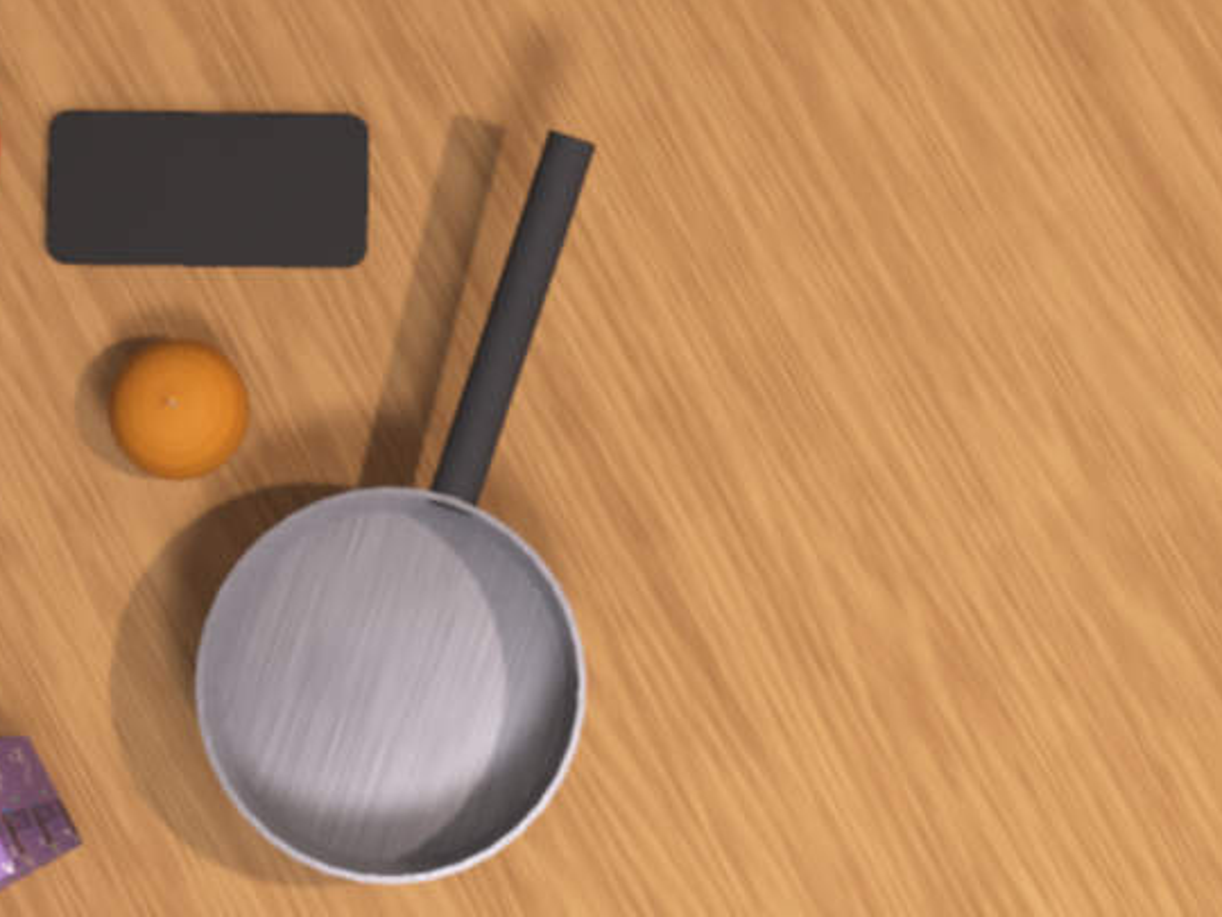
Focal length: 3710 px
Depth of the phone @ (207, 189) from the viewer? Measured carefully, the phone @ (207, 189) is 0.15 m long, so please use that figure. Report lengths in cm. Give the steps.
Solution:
Actual size ≈ 15.0 cm (your figure)
Edges: (49, 187), (368, 191)
Apparent size = sqrt((368 - 49)^2 + (191 - 187)^2) = 319 px
Depth = focal length * actual size / apparent size = 3710 * 15.0 / 319 = 174.5 cm
